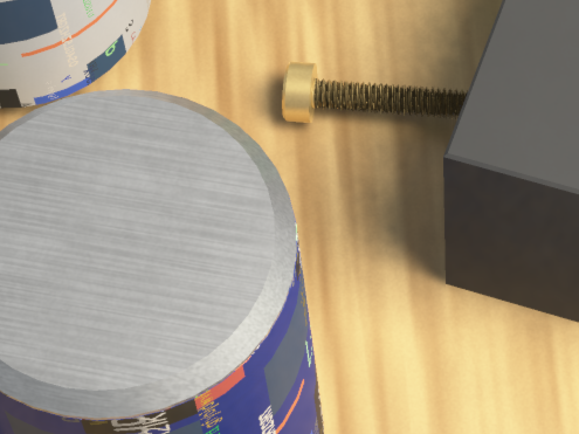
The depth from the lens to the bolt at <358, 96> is 59.3 centimeters.
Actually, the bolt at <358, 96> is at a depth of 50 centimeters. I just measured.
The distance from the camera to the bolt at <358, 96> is 50 centimeters.
